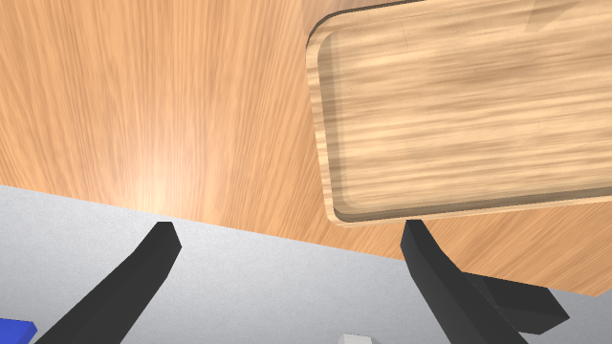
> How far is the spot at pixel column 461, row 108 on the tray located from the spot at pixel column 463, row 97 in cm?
roughly 0.7 cm
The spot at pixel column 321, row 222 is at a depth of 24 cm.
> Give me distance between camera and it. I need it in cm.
24 cm, going by the figure you gave.
